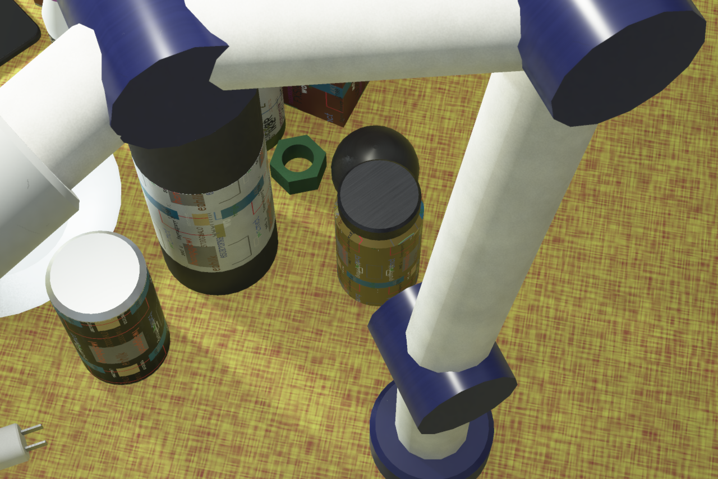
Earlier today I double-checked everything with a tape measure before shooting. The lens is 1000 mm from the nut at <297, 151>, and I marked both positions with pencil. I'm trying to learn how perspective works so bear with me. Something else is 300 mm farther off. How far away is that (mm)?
1300 mm.
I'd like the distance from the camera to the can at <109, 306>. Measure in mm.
820 mm.
